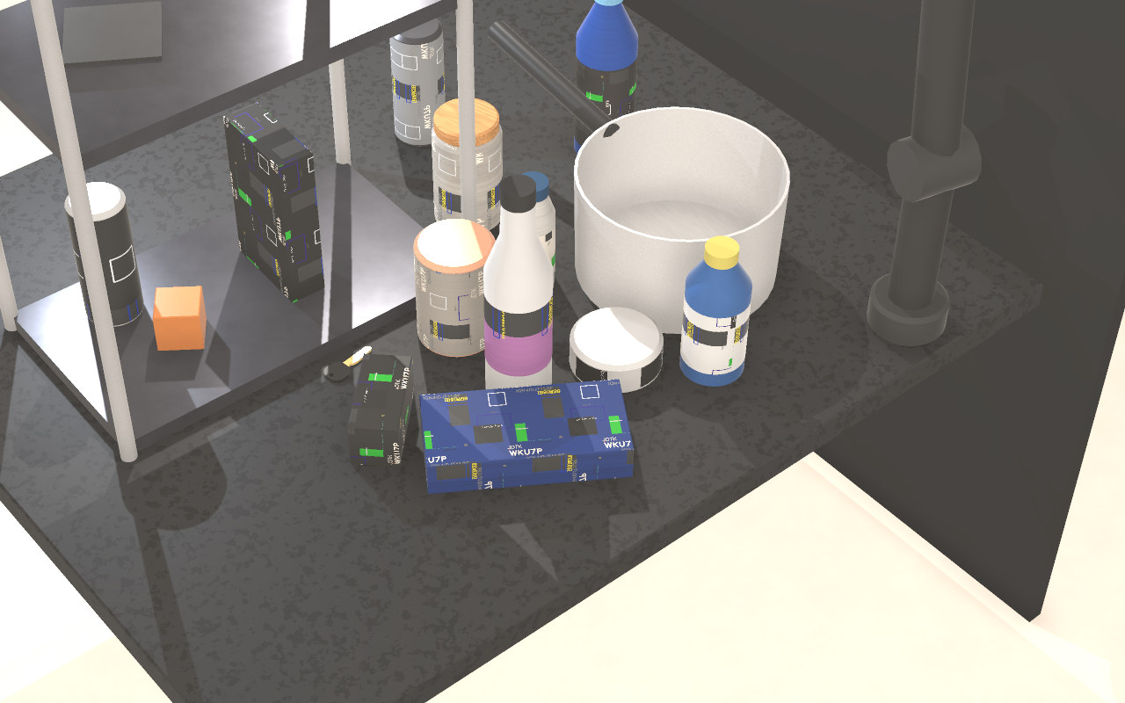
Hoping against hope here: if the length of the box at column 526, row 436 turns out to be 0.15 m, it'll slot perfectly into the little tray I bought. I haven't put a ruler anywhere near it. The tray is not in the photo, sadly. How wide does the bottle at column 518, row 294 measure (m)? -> Approximately 0.06 m.
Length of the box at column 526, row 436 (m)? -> close to 0.18 m
